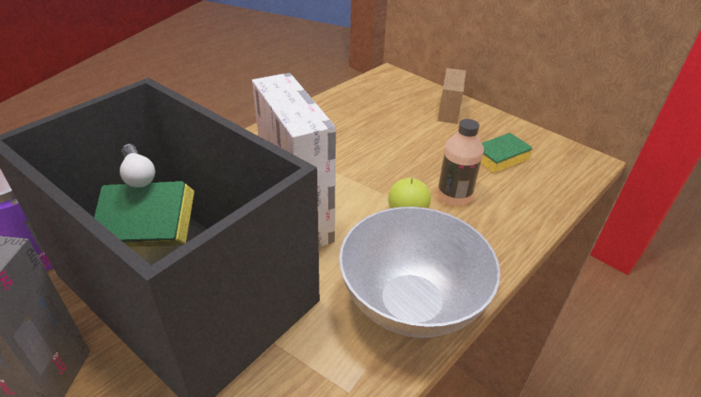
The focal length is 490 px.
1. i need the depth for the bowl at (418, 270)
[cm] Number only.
69.1
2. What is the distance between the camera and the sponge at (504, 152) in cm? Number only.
88.3
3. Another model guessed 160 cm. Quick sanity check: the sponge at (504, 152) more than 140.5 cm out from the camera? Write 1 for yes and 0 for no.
0
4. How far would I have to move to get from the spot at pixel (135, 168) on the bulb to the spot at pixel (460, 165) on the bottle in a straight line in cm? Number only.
45.8
